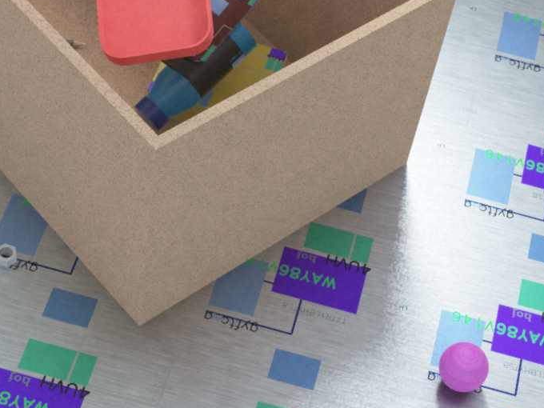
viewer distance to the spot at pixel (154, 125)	129.1 cm
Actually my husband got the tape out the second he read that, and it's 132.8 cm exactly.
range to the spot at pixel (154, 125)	132.8 cm
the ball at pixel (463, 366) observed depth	121.7 cm
